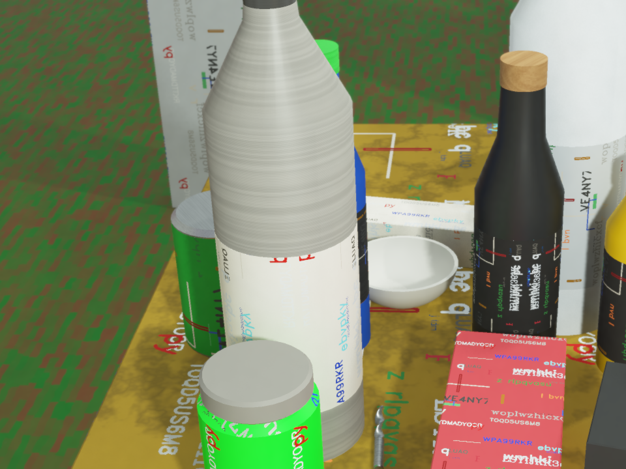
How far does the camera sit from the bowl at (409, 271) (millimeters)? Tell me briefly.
The camera sees the bowl at (409, 271) at a depth of 936 millimeters.

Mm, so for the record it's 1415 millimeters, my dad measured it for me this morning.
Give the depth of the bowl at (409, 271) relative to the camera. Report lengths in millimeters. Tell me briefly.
The bowl at (409, 271) is at a depth of 1415 millimeters.

